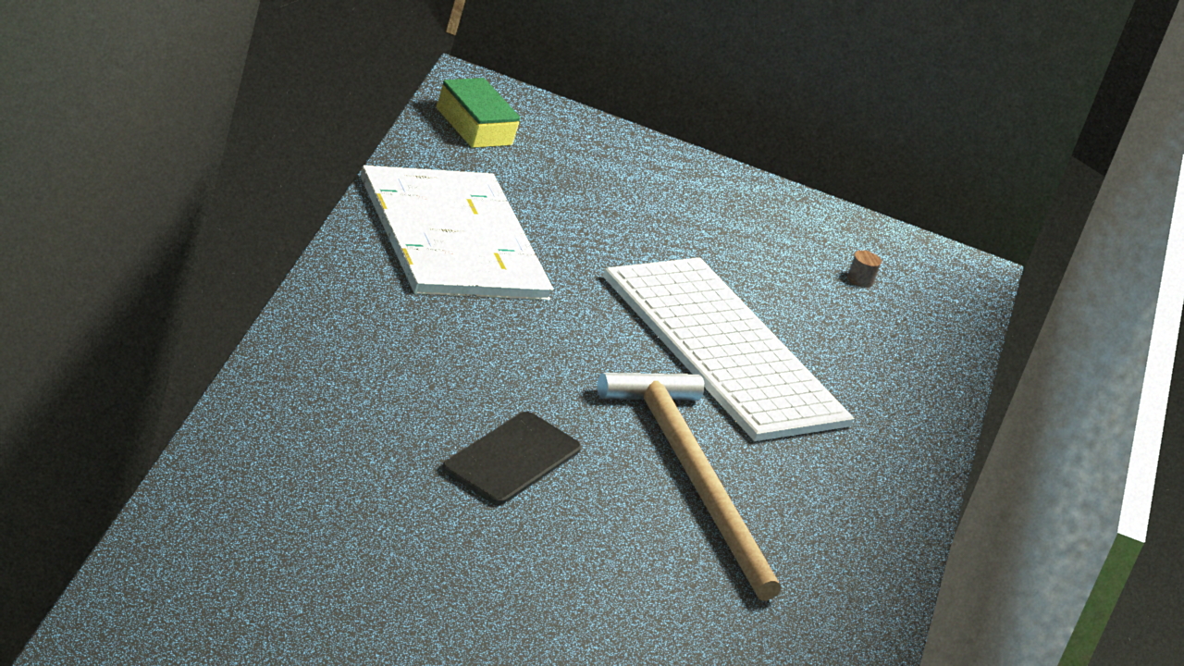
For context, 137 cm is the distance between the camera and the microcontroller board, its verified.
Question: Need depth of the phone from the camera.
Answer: ~303 cm

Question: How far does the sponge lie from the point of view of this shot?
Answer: ~353 cm

